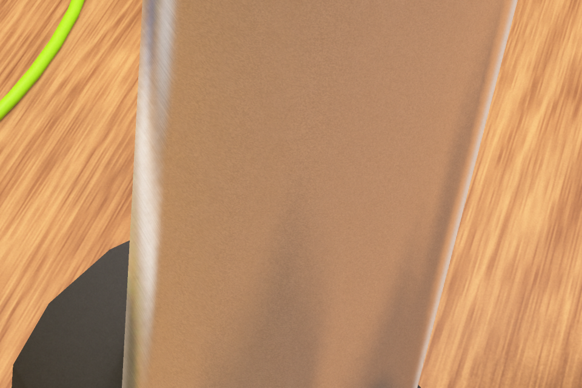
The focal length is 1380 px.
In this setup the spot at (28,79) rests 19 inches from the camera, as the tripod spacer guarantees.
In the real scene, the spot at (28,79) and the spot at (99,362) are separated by 9.1 inches, point to point.
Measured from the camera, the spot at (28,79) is 19 inches away.
